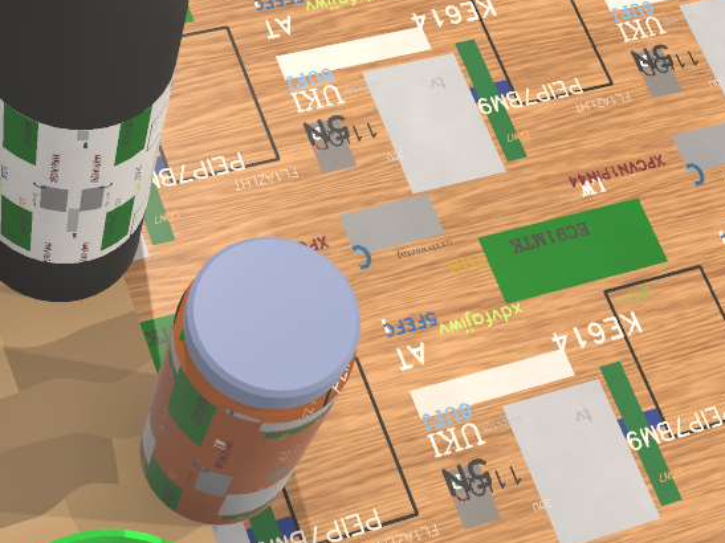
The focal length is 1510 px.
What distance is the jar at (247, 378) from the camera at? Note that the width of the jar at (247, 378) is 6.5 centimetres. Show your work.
Actual span: about 6.5 cm (given)
Edge pixels: (170, 336), (320, 426)
Apparent span = sqrt((320 - 170)^2 + (426 - 336)^2) = 175 px
Depth = focal length * actual span / apparent span = 1510 * 6.5 / 175 = 56.1 cm
